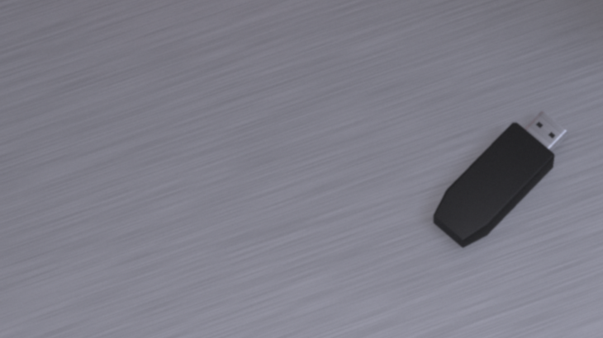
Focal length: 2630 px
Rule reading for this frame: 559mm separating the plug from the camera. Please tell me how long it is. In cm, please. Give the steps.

Depth ~ 55.9 cm, as given
Edges: (446, 233), (555, 121)
Apparent span = sqrt((555 - 446)**2 + (233 - 121)**2) = 156 px
Real span = depth * apparent span / focal length = 55.9 * 156 / 2630 = 3.3 cm
